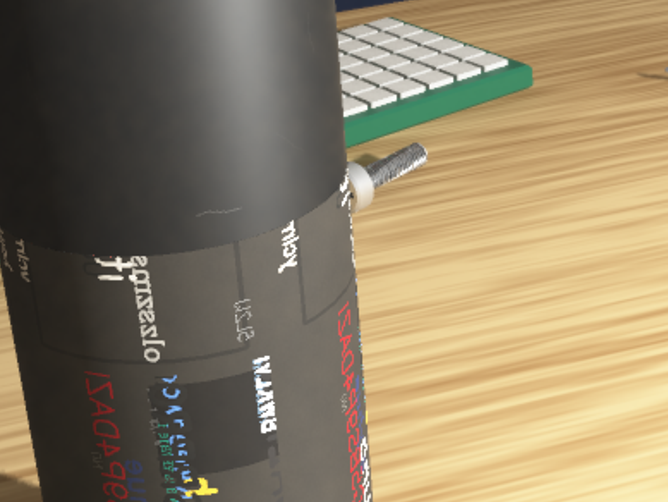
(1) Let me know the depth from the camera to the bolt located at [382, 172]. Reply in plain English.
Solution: It's 72.9 cm away.
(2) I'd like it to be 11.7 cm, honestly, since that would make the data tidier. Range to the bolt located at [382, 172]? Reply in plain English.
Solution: The bolt located at [382, 172] sits about 72.9 cm away.
